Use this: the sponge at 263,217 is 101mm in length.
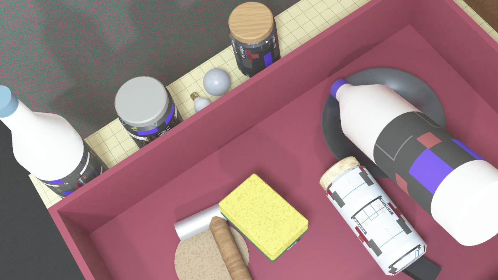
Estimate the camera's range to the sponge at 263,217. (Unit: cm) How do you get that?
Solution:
Actual size: about 10.1 cm (given)
Opposite edges: (235, 189), (292, 244)
Apparent size = sqrt((292 - 235)^2 + (244 - 189)^2) = 79 px
Focal length: about 640 px
Depth = focal length * actual size / apparent size = 640 * 10.1 / 79 = 81.8 cm
